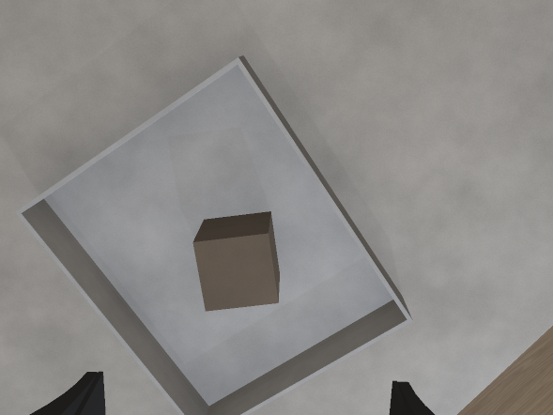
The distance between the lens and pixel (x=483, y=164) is 409 millimetres.
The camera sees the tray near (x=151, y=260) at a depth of 432 millimetres.
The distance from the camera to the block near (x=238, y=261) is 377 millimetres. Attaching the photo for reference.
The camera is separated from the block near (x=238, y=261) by 377 millimetres.
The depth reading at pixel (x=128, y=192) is 417 millimetres.
